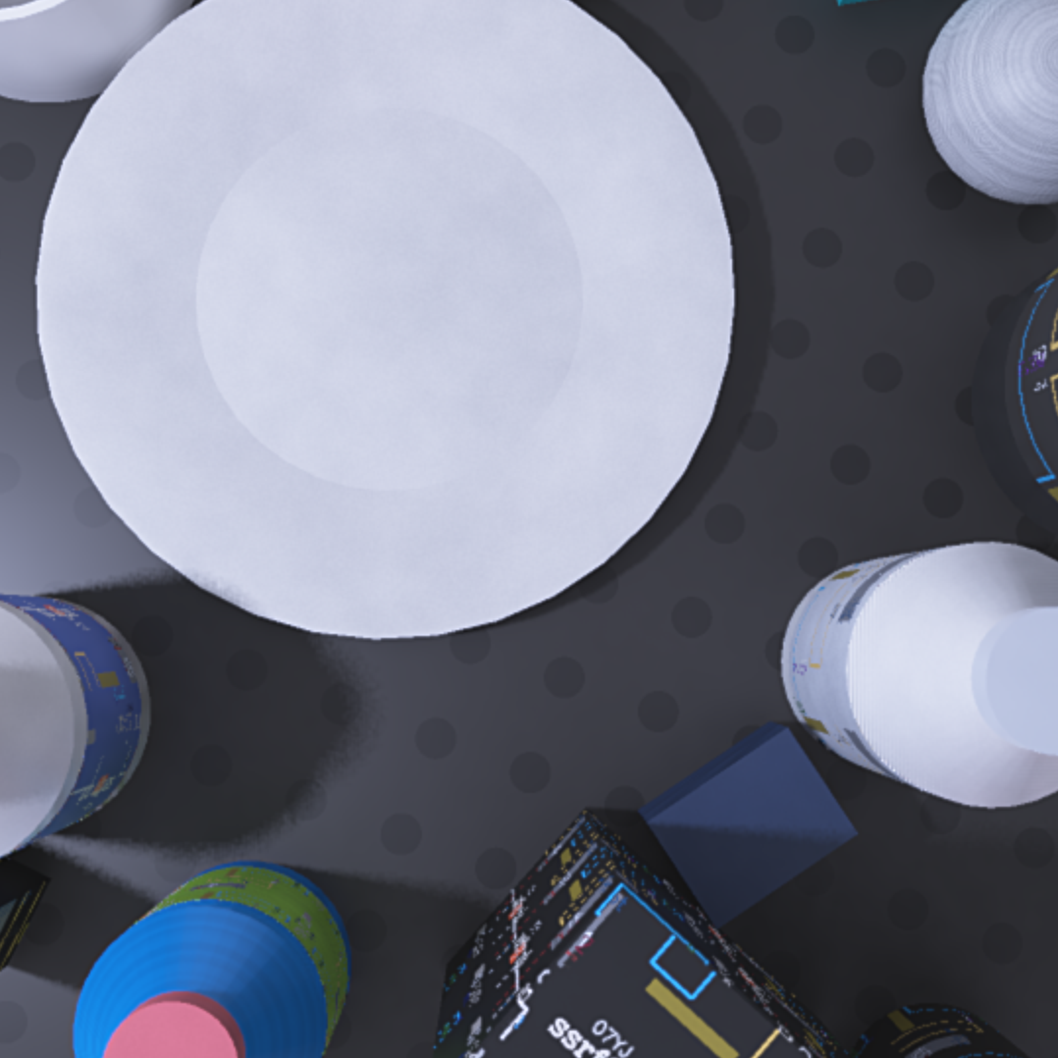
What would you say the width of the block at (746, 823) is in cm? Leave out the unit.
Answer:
4.6
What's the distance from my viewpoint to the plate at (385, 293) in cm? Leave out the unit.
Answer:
59.3
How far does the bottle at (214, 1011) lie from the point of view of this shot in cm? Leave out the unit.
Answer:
44.9
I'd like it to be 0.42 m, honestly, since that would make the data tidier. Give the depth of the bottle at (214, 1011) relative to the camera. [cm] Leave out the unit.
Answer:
44.9
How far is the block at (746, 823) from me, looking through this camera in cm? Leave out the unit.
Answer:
55.1
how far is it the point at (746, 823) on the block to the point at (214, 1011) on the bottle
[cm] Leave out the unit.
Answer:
16.6
